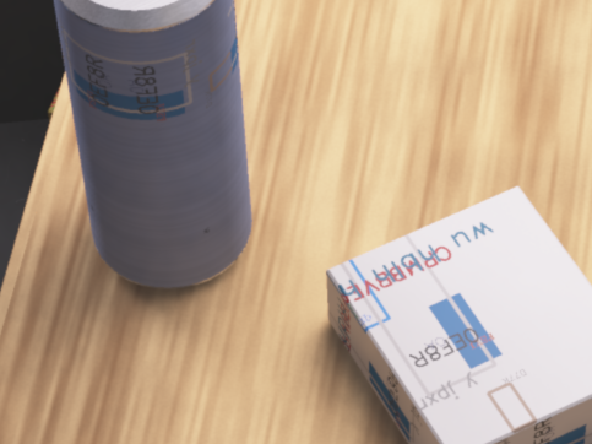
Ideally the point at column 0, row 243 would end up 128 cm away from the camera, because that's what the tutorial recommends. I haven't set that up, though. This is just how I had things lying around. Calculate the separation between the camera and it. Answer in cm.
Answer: Roughly 151.6 cm.
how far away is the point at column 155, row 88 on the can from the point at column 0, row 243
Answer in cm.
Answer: Estimated: 79.4 cm.
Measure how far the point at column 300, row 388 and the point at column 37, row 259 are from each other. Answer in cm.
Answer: It comes to 10.2 cm.
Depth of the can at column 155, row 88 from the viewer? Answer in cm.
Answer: I'd estimate 73.6 cm.
